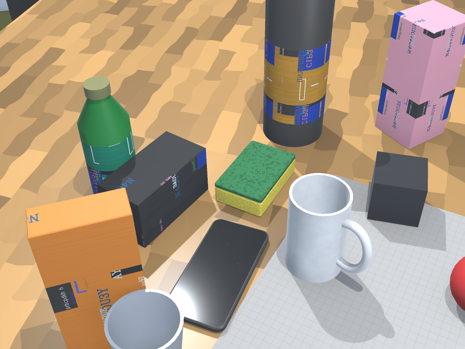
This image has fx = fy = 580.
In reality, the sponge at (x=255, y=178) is 7.2 cm wide.
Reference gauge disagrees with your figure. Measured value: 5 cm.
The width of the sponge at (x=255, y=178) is 5 cm.
